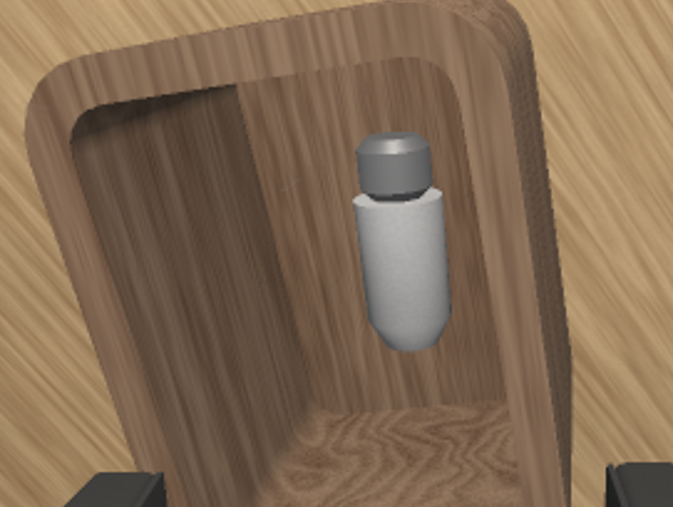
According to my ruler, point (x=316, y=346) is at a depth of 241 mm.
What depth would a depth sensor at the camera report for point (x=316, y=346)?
Based on your figure, 241 mm.
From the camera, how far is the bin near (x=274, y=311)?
227 mm.
